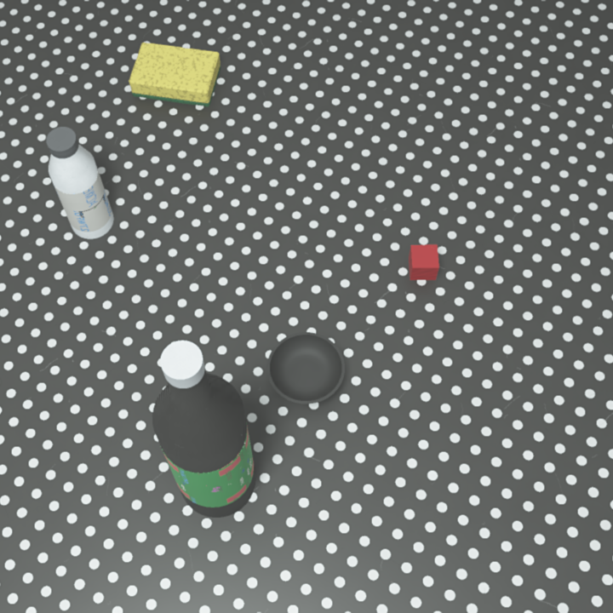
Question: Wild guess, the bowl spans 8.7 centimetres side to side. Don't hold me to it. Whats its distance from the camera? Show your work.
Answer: Real size: about 7.9 cm
Edges: (271, 385), (340, 350)
Size in the image = sqrt((340 - 271)^2 + (385 - 350)^2) = 77 px
Focal length: about 950 px
Distance from the camera = focal length * real size / size in the image = 950 * 7.9 / 77 = 97.5 cm
